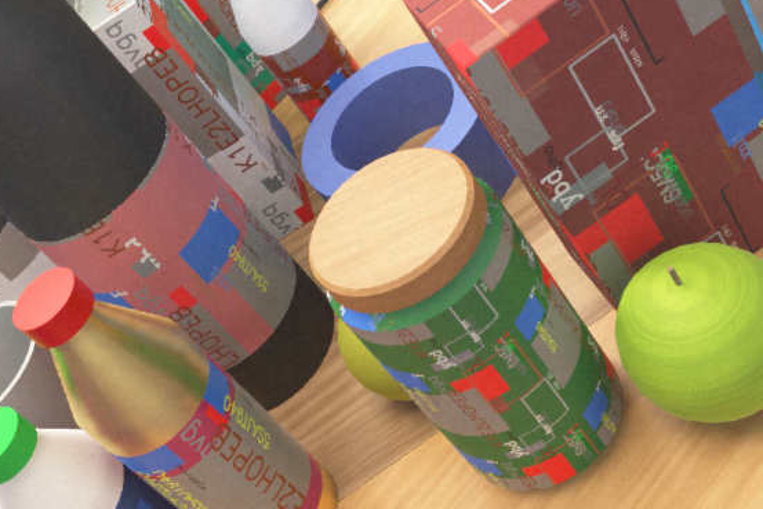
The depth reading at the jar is 45 centimeters.
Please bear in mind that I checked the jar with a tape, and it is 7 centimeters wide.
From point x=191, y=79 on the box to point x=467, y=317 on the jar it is 25 centimeters.
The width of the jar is 7 centimeters.
